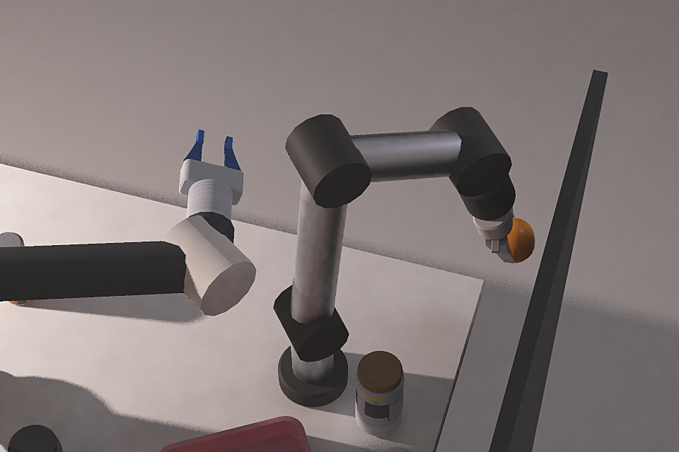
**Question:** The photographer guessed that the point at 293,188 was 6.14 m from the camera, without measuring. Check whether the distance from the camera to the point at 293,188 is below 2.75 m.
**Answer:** no

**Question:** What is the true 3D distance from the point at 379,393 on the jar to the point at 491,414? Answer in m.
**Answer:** 1.18 m

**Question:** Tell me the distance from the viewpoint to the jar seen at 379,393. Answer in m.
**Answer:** 2.12 m

